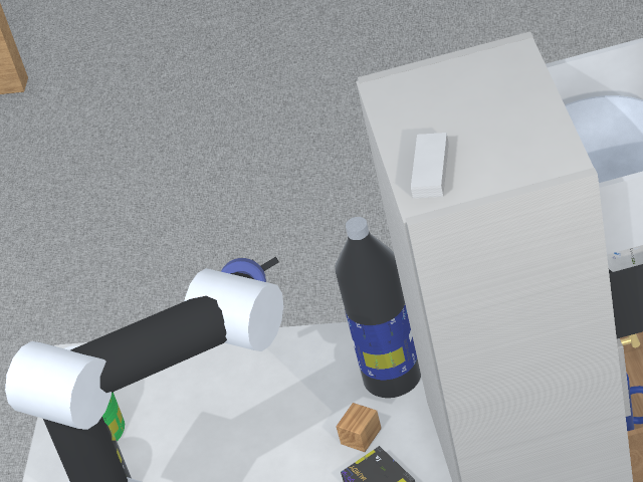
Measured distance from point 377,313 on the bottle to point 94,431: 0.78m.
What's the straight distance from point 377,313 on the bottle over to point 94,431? 0.78m
